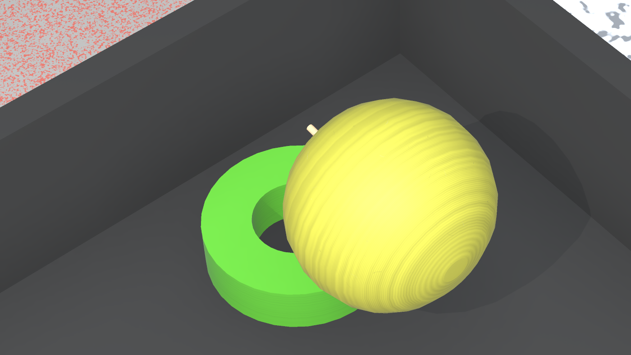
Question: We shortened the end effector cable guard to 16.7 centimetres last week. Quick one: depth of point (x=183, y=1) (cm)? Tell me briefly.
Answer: About 164.4 cm from the camera.

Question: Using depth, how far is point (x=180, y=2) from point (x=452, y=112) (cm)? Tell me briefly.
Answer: roughly 99.5 cm

